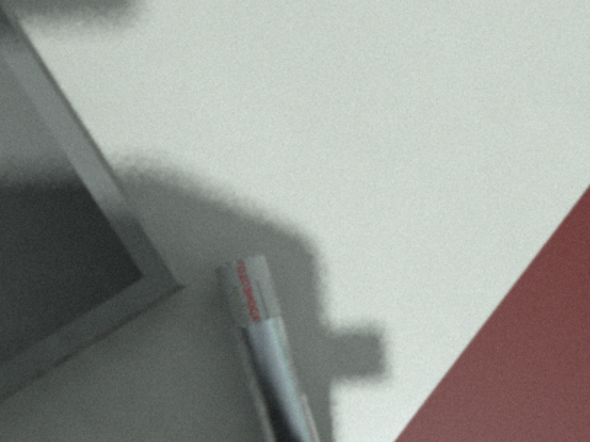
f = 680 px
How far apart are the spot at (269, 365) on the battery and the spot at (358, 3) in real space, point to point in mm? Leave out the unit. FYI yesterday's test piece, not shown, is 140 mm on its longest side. 83
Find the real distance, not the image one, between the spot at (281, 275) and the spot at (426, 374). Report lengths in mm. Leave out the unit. 39
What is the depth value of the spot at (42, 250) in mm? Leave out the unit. 141
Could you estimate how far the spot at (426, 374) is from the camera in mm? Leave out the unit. 148
